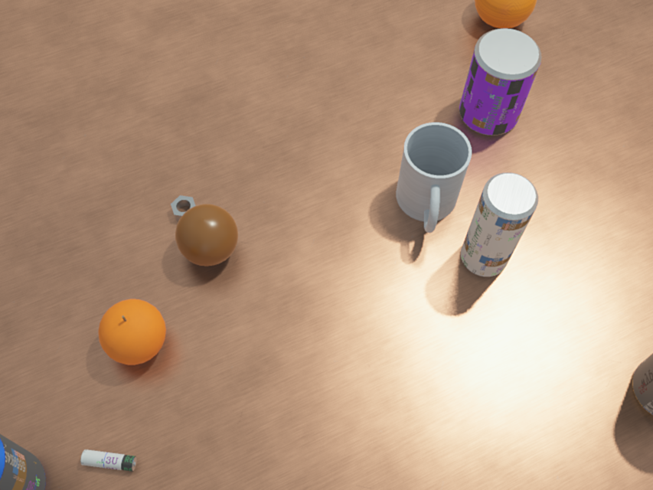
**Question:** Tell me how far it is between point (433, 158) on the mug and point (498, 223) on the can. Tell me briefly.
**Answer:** About 0.168 metres, straight-line.

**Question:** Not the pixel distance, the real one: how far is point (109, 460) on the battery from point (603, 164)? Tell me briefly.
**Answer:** Just about 0.641 metres.

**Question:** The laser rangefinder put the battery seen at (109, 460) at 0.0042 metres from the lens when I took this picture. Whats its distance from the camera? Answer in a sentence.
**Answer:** 0.0042 metres can't be right. It looks like about 0.697 metres.

